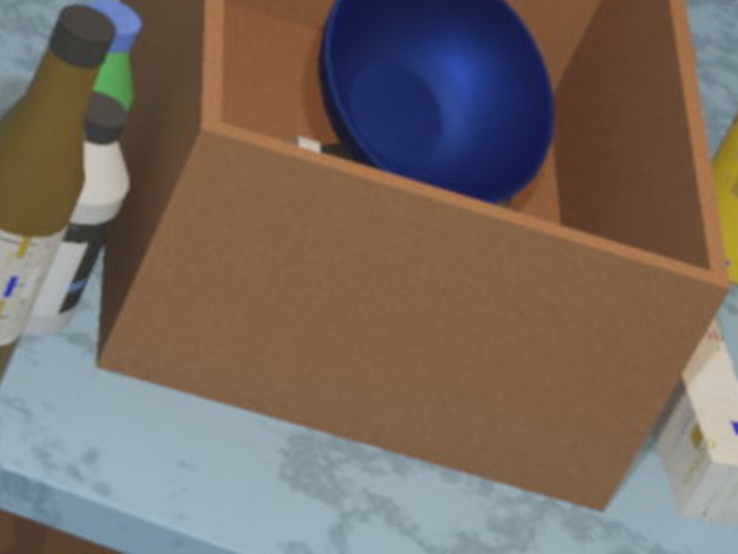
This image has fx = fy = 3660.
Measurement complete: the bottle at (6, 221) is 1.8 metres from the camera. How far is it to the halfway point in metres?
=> 0.9 metres.
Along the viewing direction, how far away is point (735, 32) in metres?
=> Roughly 2.5 metres.
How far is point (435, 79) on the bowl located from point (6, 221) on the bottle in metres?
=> Roughly 0.4 metres.
